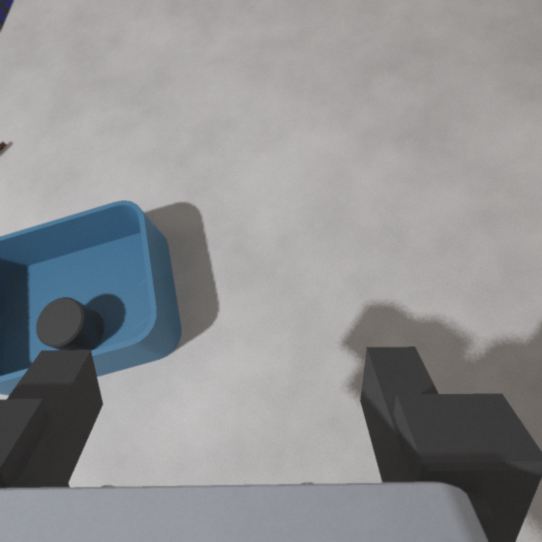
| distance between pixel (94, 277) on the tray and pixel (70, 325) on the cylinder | 1.8 inches |
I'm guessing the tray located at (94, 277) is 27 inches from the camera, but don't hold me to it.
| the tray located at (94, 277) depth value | 10.9 inches |
